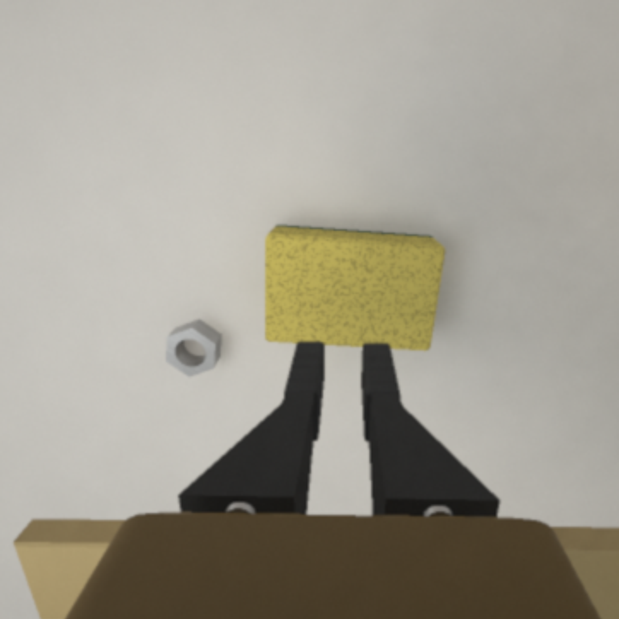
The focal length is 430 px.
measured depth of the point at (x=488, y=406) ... 12.4 inches.
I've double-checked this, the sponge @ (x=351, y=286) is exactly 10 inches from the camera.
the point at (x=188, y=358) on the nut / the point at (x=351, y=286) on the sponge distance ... 5.2 inches.
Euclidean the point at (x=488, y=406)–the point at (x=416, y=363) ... 2.7 inches.
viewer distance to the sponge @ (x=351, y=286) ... 10 inches.
